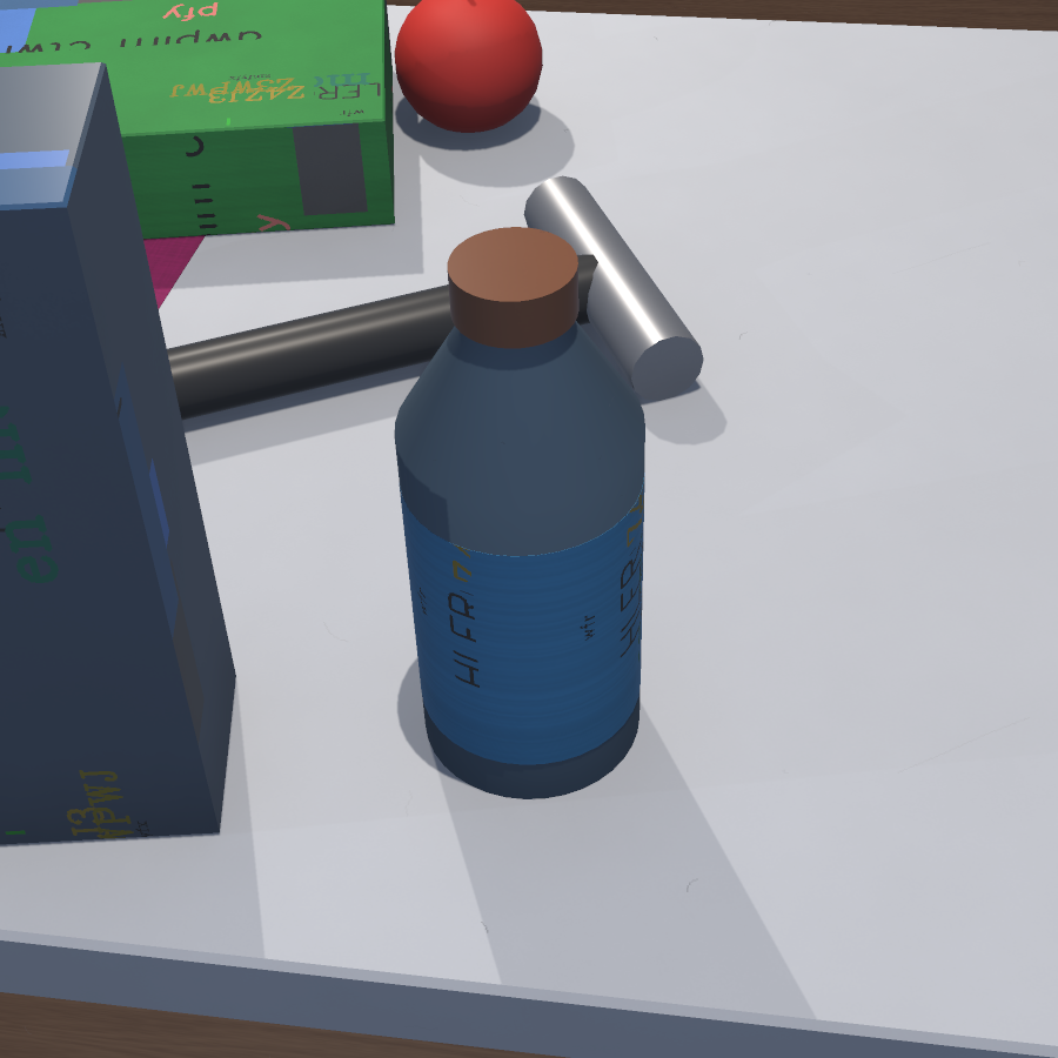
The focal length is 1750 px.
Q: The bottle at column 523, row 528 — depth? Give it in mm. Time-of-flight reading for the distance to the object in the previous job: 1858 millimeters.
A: The bottle at column 523, row 528 is at a depth of 415 millimeters.
